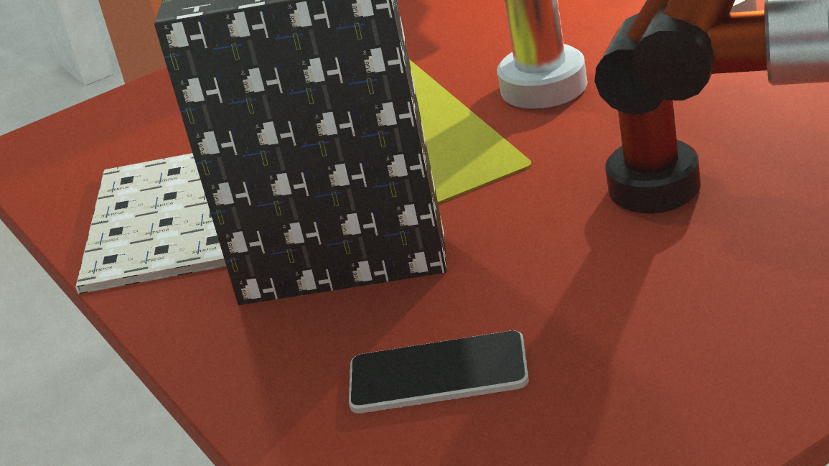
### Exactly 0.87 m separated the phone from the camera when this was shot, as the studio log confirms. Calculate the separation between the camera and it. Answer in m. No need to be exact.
0.87 m

